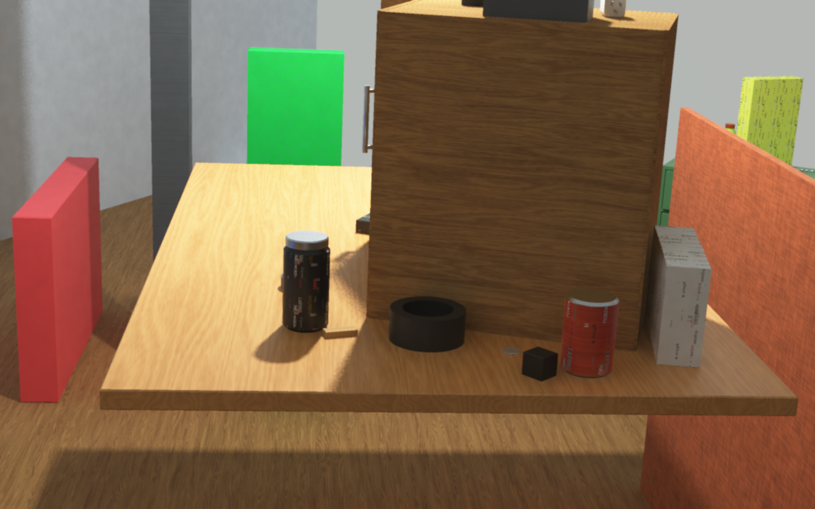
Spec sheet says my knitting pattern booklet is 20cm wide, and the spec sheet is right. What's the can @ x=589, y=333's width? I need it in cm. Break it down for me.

Distance ≈ 169.5 cm
Endpoints: (562, 330), (615, 335)
Span in the image = √((615 − 562)² + (335 − 330)²) = 53 px
Focal length ≈ 1230 px
True span = distance × span in the image / focal length = 169.5 × 53 / 1230 = 7.3 cm
